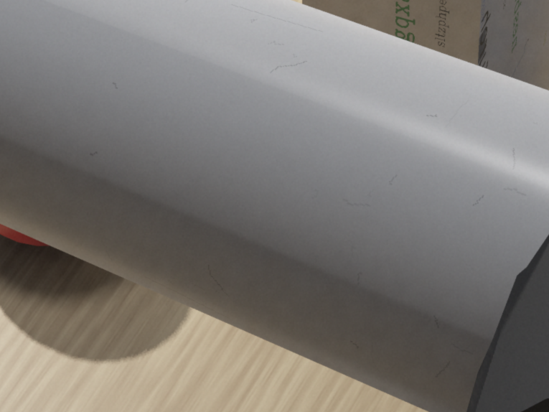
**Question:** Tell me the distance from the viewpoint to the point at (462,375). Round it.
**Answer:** It's 19 inches away.

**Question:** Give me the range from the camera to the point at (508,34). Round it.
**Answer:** Approximately 38 inches.

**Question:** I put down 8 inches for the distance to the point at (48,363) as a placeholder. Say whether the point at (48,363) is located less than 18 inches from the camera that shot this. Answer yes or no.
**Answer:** No

